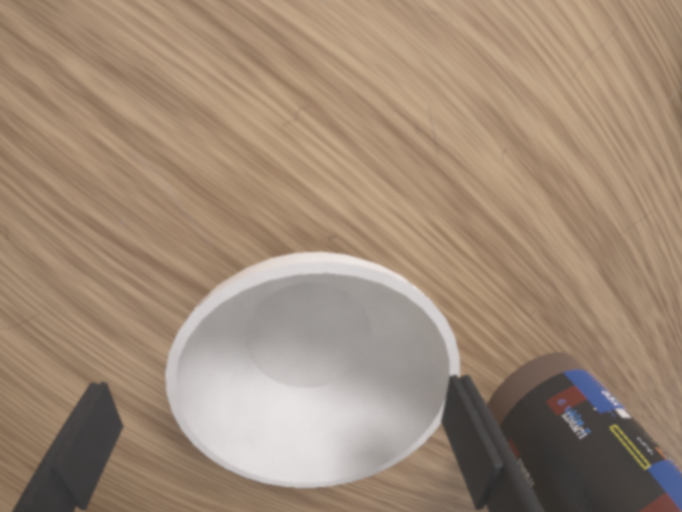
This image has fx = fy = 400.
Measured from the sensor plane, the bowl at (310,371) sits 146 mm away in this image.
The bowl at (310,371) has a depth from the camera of 146 mm.
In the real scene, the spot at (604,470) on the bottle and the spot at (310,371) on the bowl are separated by 115 mm, point to point.
